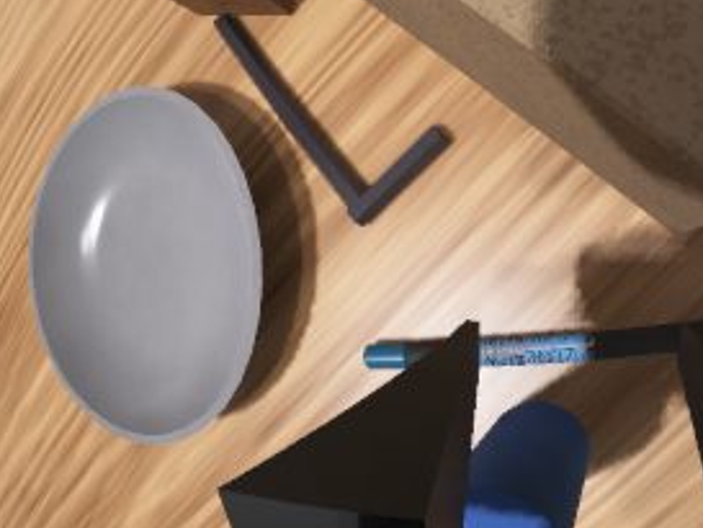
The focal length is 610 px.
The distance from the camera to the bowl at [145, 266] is 20.2 cm.
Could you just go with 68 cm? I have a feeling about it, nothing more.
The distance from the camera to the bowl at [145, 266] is 20.2 cm.
